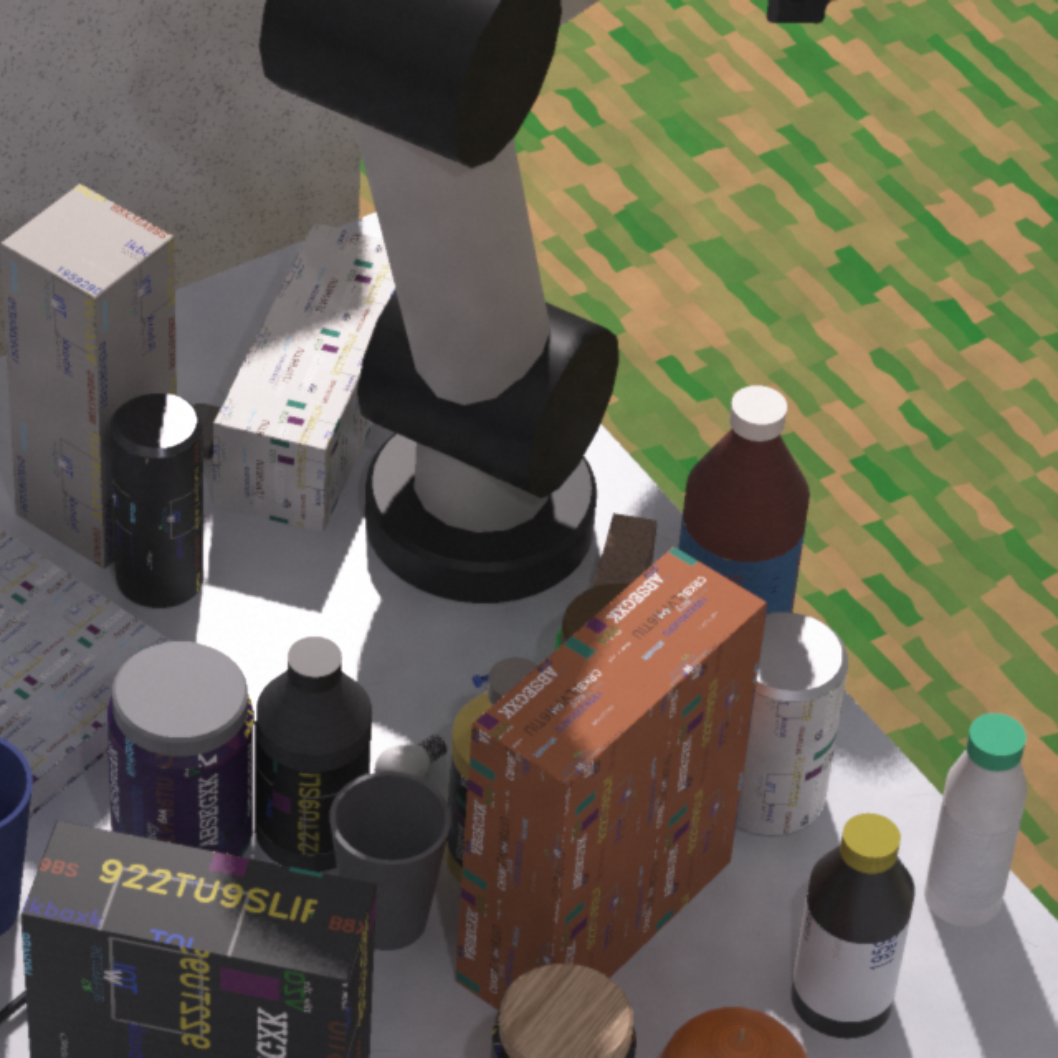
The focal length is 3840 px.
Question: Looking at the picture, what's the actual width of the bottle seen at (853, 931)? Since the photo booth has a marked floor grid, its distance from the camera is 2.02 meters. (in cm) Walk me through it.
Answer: Distance from the camera ≈ 202.0 cm (given)
Opposite edges: (804, 916), (907, 934)
Span in pixels = √((907 - 804)² + (934 - 916)²) = 105 px
True span = distance from the camera · span in pixels / focal length = 202.0 · 105 / 3840 = 5.5 cm
